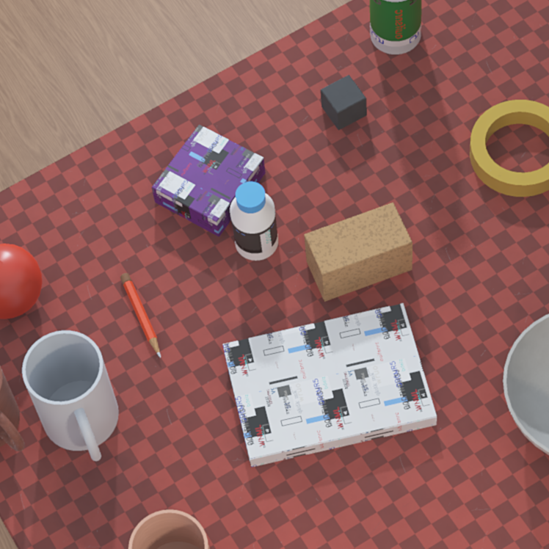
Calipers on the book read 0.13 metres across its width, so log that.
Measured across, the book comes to 0.13 metres.
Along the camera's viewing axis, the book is 1.81 metres out.
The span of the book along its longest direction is 0.19 metres.
